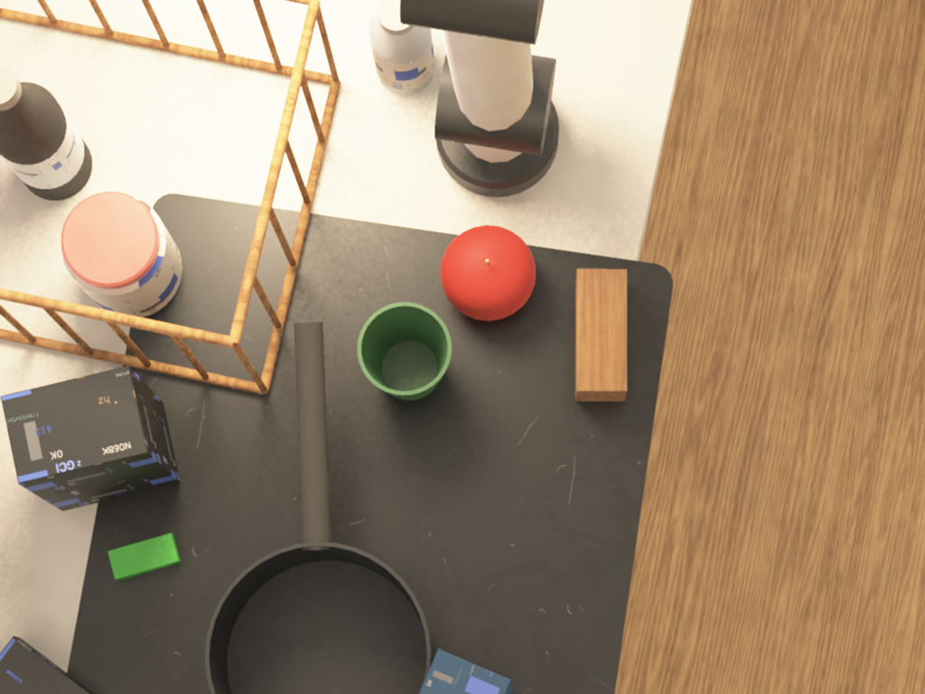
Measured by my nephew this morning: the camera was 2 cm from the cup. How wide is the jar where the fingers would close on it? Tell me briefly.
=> It measures about 0.08 meters.
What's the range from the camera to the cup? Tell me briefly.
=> Roughly 1.96 meters. The 2 cm figure must have the wrong number or unit.
